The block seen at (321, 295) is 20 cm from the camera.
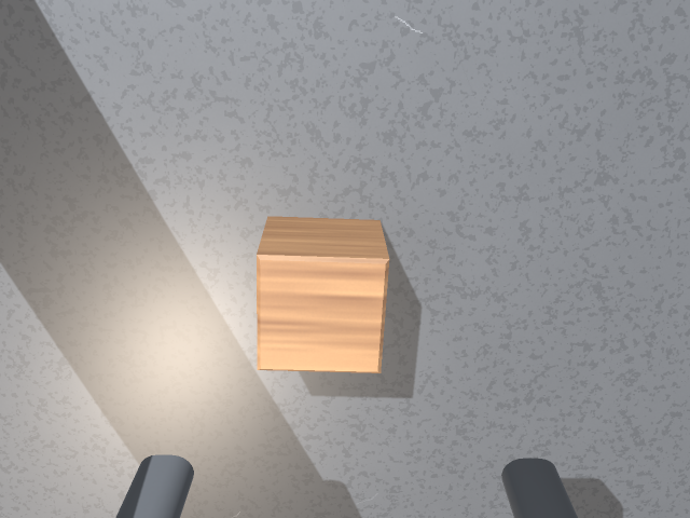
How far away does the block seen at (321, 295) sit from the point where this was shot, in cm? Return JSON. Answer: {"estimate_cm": 20}
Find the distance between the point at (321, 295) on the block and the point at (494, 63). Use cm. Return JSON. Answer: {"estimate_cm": 9.9}
